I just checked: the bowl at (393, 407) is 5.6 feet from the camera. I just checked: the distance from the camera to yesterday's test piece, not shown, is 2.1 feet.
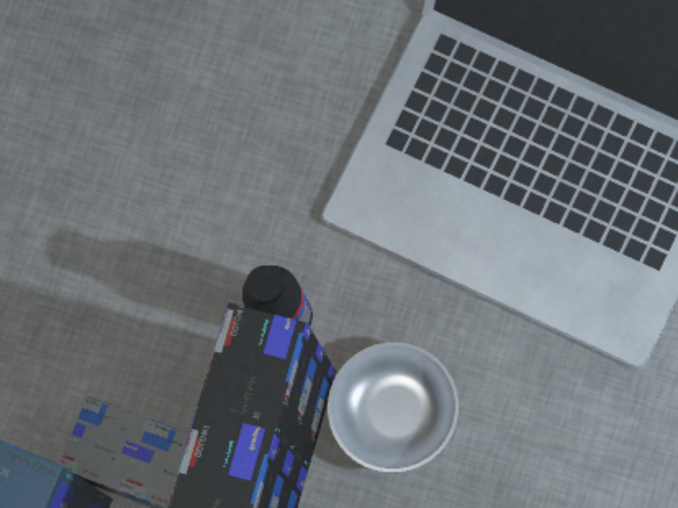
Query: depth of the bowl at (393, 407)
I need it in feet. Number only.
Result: 5.6
